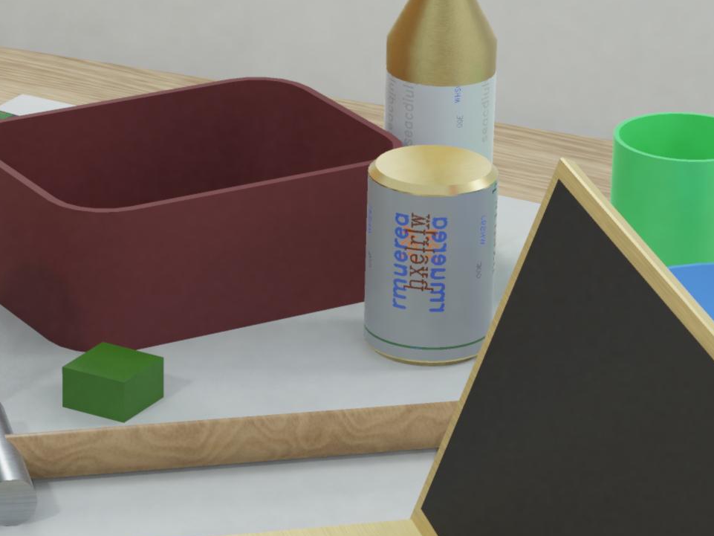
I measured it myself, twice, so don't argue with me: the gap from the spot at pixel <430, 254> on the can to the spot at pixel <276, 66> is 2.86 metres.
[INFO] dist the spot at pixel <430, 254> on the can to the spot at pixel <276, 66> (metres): 2.86
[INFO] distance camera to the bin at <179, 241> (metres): 2.21
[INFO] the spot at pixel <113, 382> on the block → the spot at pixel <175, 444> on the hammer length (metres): 0.08
